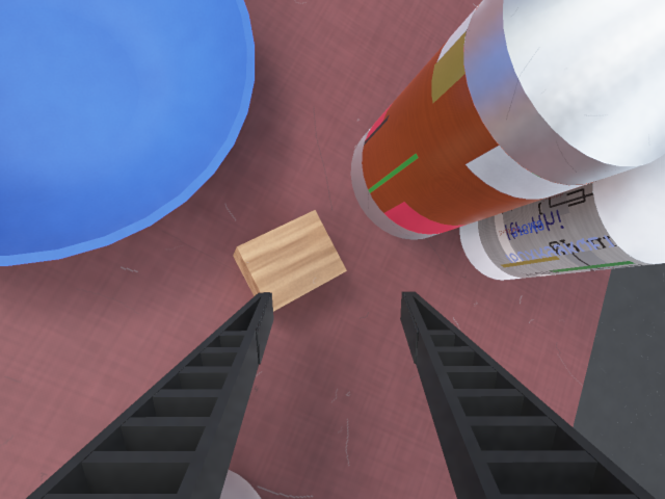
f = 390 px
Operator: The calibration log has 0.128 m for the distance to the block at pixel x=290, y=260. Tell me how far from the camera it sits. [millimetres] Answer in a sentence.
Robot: The block at pixel x=290, y=260 has a depth from the camera of 128mm.
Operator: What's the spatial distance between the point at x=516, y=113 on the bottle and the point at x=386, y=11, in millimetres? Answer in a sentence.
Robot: The direct distance between the point at x=516, y=113 on the bottle and the point at x=386, y=11 works out to 130mm.
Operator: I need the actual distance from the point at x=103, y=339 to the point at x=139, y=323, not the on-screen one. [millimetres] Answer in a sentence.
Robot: The direct distance between the point at x=103, y=339 and the point at x=139, y=323 works out to 12mm.
